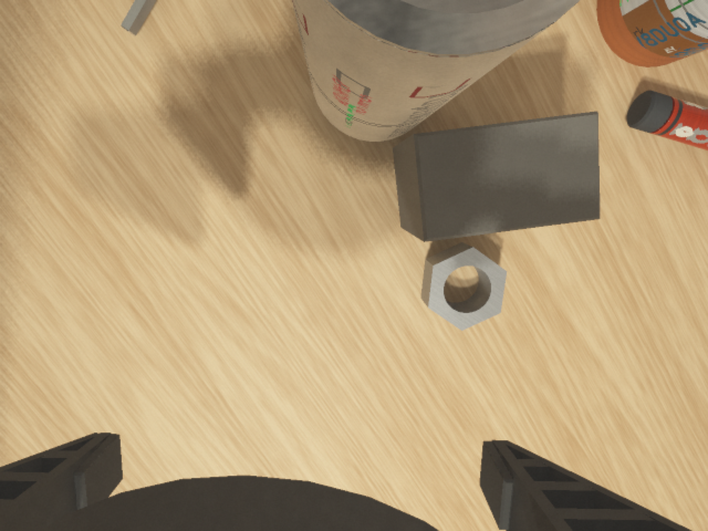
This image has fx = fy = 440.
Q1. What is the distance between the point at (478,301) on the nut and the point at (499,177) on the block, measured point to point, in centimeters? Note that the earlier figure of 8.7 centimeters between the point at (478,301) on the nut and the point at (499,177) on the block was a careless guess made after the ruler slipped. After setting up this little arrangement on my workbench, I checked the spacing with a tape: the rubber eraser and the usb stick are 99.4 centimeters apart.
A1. 7.1 centimeters

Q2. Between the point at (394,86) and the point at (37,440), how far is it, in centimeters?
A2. 23.5 centimeters

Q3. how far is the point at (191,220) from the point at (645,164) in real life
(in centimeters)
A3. 20.6 centimeters

